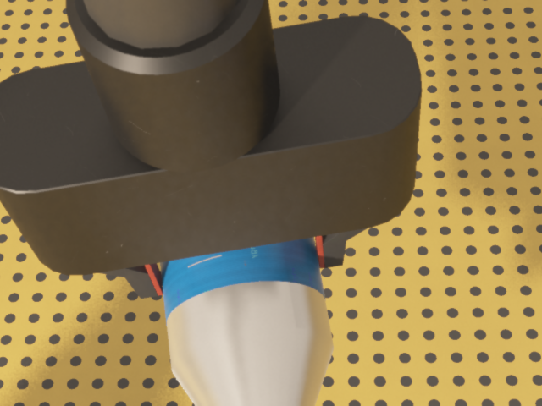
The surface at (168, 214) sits 14 inches from the camera.
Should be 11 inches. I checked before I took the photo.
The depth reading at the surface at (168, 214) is 11 inches.
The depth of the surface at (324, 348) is 13 inches.
